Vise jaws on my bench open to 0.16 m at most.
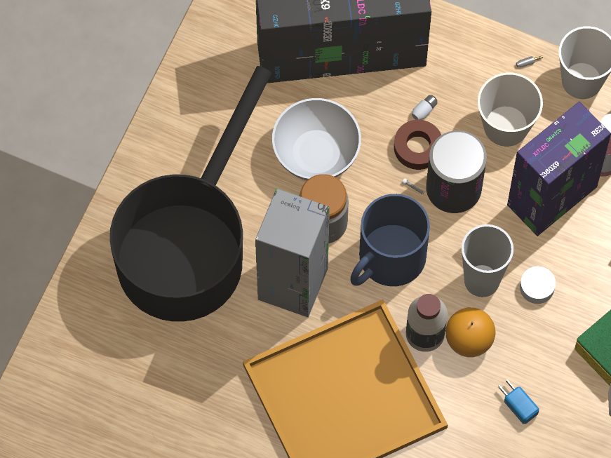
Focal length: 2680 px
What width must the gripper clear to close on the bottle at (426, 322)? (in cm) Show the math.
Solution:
Distance ≈ 340.3 cm
Endpoints: (407, 320), (446, 324)
Size in the image = sqrt((446 - 407)^2 + (324 - 320)^2) = 39 px
Real size = distance * size in the image / focal length = 340.3 * 39 / 2680 = 5.0 cm
